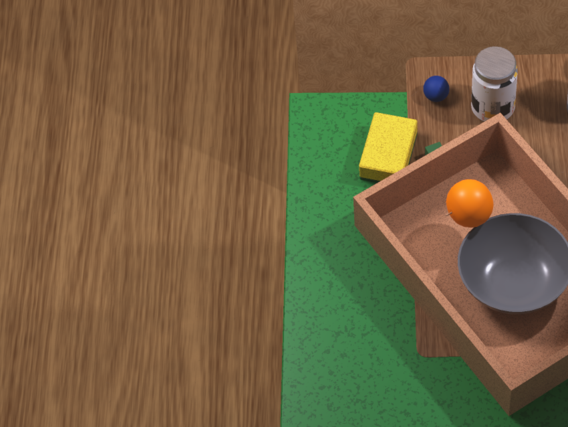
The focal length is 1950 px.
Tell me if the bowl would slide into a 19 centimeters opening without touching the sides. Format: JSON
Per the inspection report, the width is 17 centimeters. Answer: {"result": true}
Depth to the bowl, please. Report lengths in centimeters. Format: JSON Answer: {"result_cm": 311}
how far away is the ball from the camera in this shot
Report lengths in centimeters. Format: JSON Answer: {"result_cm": 325}
